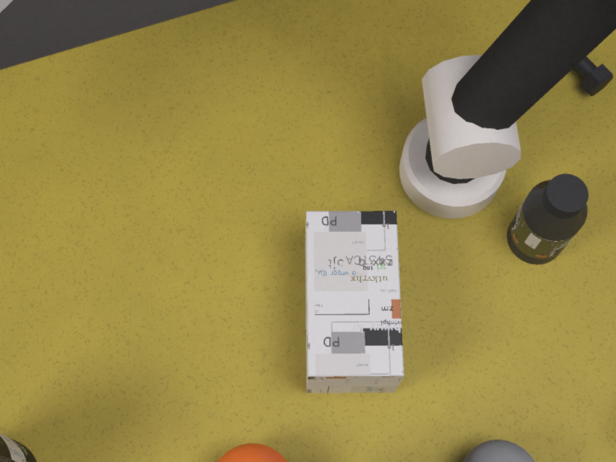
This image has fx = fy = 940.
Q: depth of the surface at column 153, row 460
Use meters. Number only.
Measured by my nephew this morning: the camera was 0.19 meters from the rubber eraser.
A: 0.707
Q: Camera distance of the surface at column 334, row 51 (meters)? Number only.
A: 0.827
